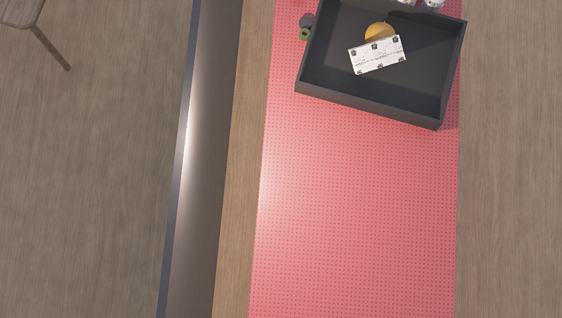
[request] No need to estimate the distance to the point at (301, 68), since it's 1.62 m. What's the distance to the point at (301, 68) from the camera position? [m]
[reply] 1.62
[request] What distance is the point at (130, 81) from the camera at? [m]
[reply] 2.46
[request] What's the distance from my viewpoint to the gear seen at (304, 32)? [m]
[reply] 1.7
